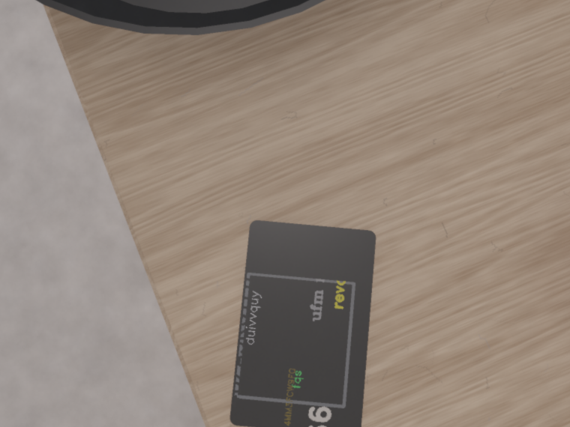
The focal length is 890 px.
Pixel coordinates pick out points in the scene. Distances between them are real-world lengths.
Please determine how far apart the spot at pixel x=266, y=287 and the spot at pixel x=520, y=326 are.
107 mm
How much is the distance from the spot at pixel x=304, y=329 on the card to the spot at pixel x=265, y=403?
34 mm
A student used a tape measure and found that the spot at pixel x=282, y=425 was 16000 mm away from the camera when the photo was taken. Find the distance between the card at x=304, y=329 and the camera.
369 mm
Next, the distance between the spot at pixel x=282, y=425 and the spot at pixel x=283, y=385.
16 mm
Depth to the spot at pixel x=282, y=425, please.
That 16000 mm doesn't fit this picture. I'd estimate 362 mm.
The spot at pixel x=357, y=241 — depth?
376 mm
